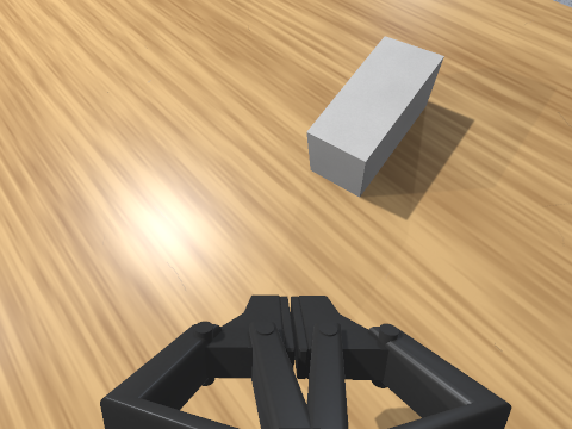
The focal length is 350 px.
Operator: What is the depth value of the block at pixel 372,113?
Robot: The camera is 17.1 cm from the block at pixel 372,113.
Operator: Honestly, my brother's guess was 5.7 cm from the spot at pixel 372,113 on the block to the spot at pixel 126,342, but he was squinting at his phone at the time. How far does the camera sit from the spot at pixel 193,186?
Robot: It's 21 cm away.
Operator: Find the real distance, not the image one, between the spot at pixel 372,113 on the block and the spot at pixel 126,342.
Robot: It's about 17.1 cm.
